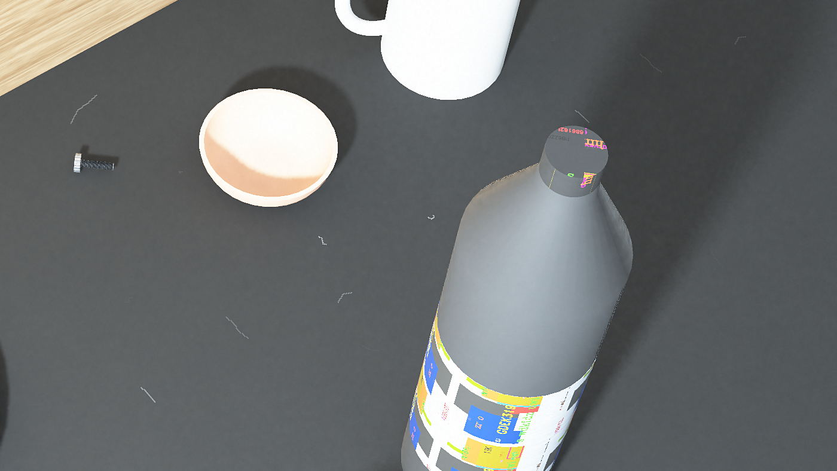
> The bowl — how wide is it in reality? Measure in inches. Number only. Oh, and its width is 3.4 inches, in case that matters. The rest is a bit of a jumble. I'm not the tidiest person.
3.4
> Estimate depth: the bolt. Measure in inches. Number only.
51
